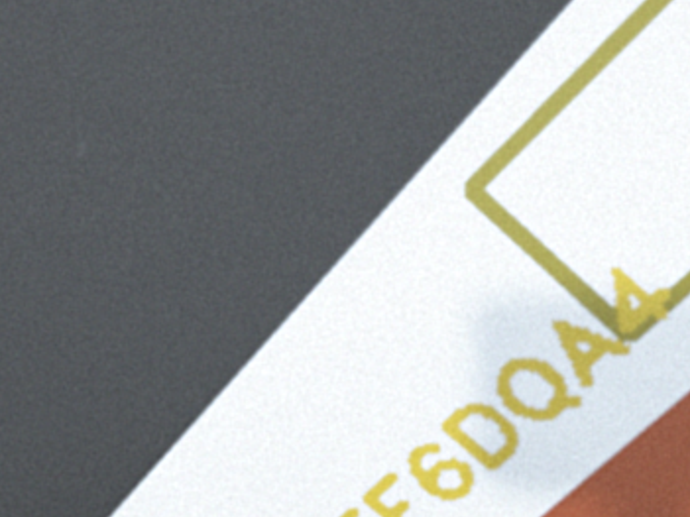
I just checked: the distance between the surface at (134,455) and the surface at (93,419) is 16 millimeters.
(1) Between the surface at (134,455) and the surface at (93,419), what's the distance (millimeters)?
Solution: 16 millimeters
